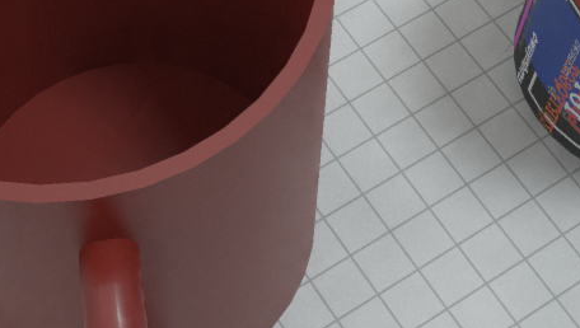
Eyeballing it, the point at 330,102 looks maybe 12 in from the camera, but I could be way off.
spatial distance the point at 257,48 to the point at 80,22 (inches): 1.8
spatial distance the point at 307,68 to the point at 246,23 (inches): 3.5
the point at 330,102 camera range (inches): 12.1
